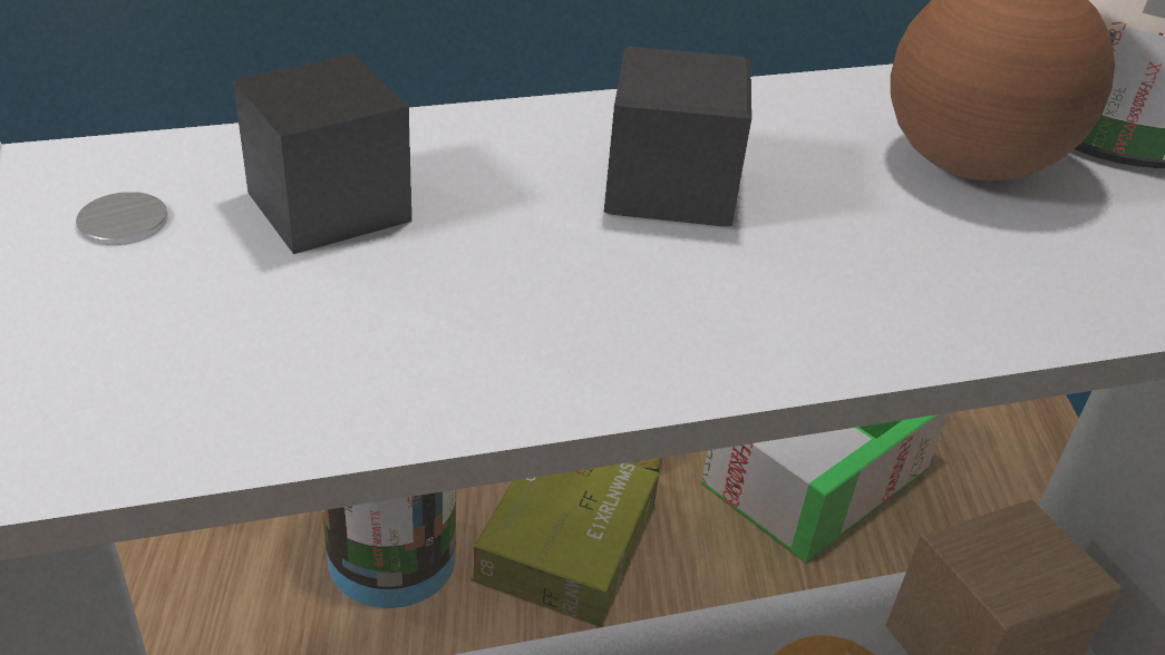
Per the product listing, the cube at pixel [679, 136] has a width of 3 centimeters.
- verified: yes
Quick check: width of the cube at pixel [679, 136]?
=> 3 centimeters.
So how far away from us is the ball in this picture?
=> 25.8 centimeters.
